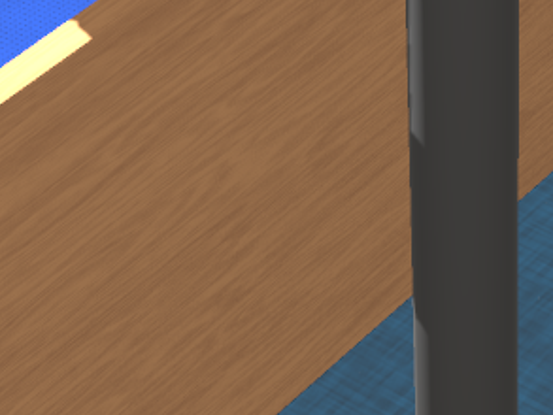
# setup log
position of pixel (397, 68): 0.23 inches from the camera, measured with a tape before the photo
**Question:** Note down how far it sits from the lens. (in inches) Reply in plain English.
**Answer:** Roughly 65.7 inches. The 0.23 inches figure must have the wrong number or unit.

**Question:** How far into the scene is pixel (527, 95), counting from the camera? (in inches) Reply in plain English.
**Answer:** 72.1 inches.

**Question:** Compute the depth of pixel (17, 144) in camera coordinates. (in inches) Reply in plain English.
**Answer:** Pixel (17, 144) sits about 54 inches away.

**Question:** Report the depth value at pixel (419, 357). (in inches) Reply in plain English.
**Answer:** It's roughly 47.8 inches from the lens.

